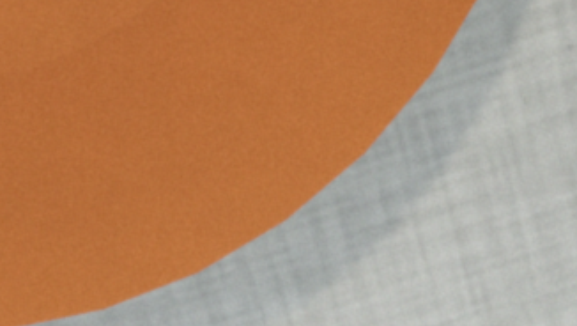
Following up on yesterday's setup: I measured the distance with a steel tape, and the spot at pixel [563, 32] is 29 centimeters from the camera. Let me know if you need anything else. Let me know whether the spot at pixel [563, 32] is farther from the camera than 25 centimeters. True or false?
true
